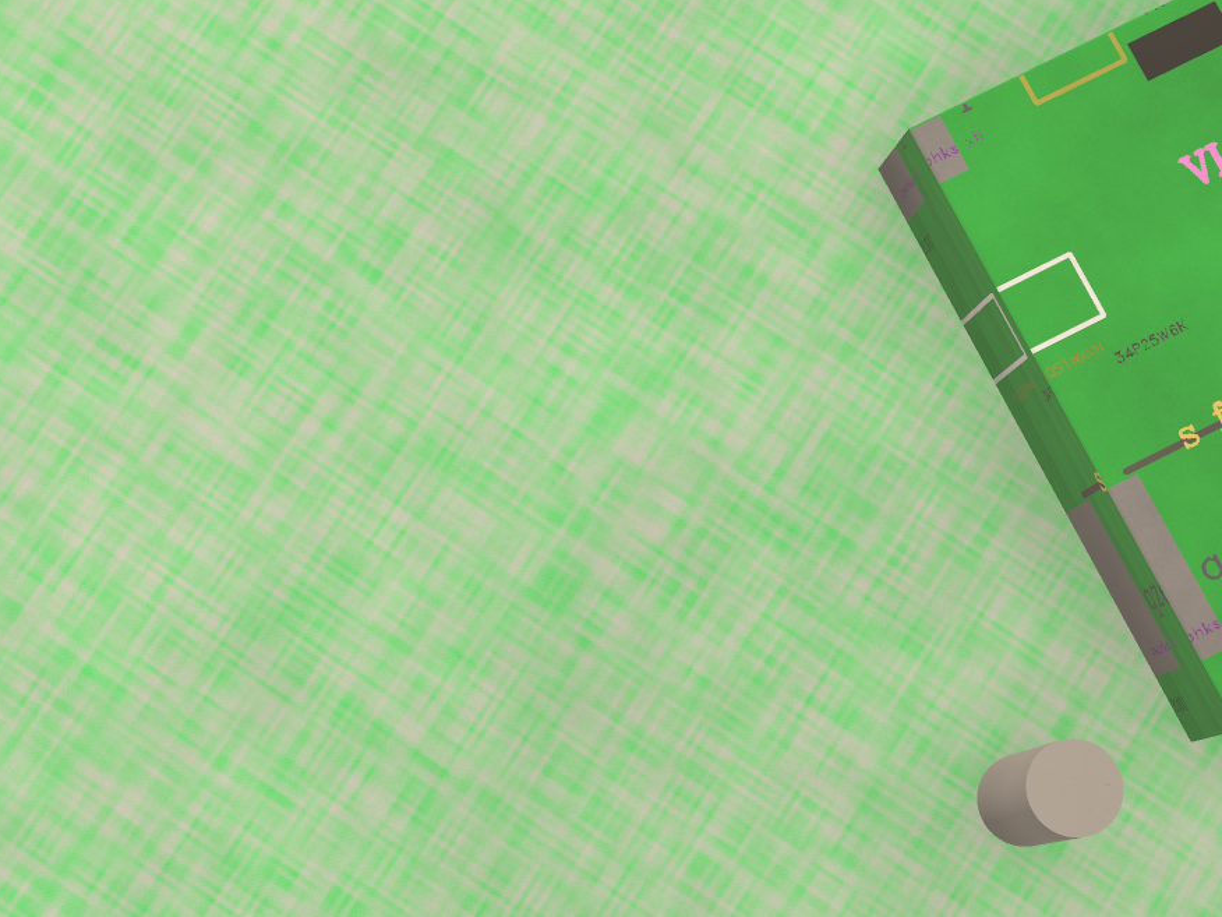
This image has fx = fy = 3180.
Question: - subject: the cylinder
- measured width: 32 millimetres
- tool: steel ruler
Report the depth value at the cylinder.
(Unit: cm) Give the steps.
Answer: True size ≈ 3.2 cm (as stated)
Opposite edges: (1038, 747), (1062, 840)
Size in pixels = √((1062 − 1038)² + (840 − 747)²) = 96 px
Distance from the camera = focal length × true size / size in pixels = 3180 × 3.2 / 96 = 106.0 cm
